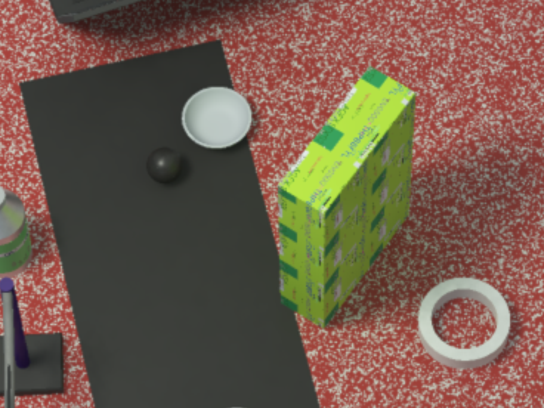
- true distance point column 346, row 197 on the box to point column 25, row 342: 41 centimeters
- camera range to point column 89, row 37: 363 centimeters
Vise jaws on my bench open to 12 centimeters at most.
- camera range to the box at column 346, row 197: 323 centimeters
